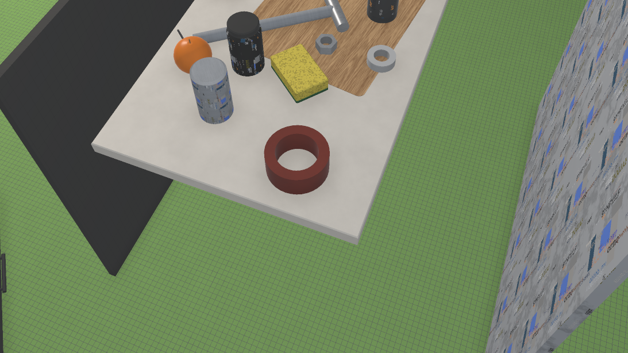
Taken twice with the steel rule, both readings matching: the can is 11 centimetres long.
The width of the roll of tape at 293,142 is 9 centimetres.
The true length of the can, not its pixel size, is 11 centimetres.
